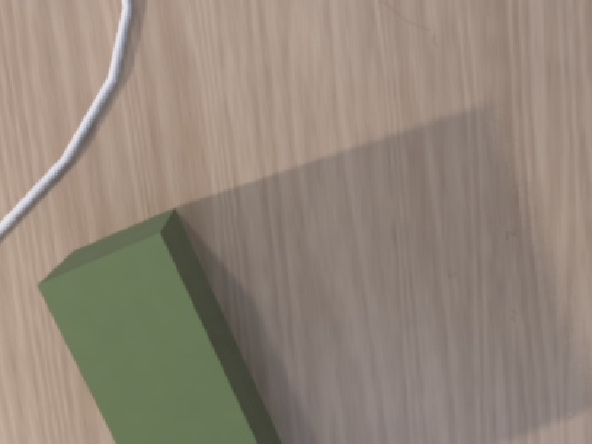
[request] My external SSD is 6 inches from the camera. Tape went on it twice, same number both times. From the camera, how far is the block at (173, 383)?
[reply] Around 9 inches.
